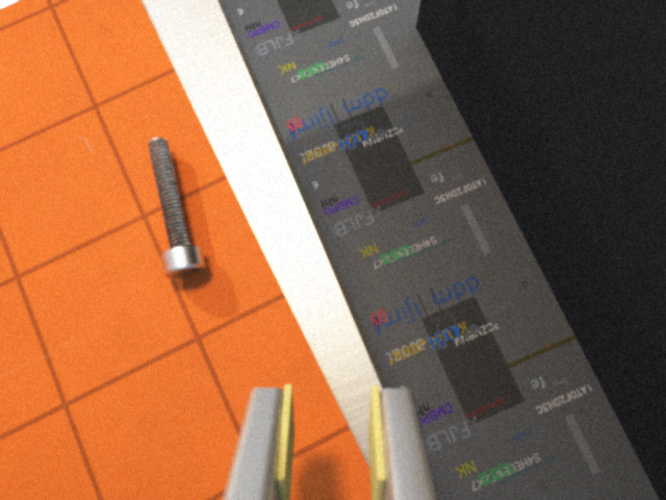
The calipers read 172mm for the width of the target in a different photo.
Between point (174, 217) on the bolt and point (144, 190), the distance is 18mm.
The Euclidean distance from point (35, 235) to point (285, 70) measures 922mm.
